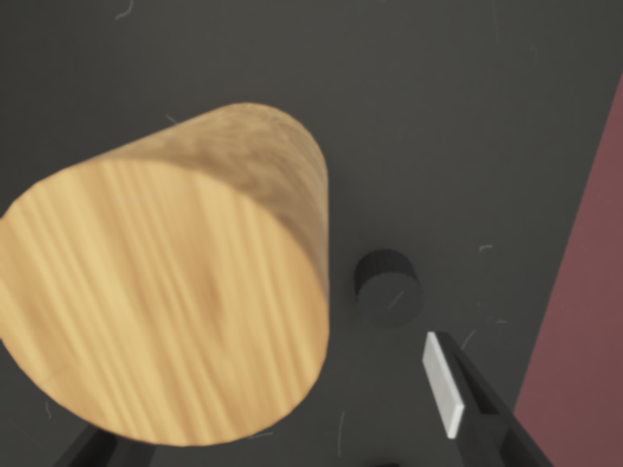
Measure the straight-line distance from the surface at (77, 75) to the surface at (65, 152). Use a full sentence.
Taking depth into account, the surface at (77, 75) and the surface at (65, 152) are 2.1 centimeters apart.

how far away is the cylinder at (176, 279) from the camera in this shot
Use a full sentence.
In camera coordinates, the cylinder at (176, 279) has a depth of 4.4 centimeters.

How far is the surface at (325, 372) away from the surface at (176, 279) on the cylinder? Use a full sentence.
Measured in 3D, the distance from the surface at (176, 279) on the cylinder to the surface at (325, 372) is 9.8 centimeters.

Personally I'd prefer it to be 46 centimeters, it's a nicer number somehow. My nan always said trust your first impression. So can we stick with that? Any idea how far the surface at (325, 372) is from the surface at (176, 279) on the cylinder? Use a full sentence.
The segment joining the surface at (176, 279) on the cylinder and the surface at (325, 372) has a length of 9.8 centimeters.

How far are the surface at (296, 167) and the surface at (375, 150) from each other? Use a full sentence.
Between the surface at (296, 167) and the surface at (375, 150), the distance is 4.3 centimeters.

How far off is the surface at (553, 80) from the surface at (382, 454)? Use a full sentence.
A string stretched from the surface at (382, 454) to the surface at (553, 80) would measure 13.4 centimeters.

